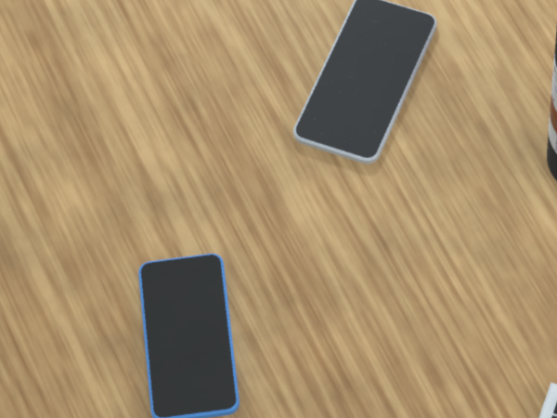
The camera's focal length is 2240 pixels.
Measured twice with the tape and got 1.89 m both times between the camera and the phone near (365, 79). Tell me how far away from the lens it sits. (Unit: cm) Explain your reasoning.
Distance ~ 189.0 cm (from the question)
No estimate is needed, so the answer is 189.0 cm.
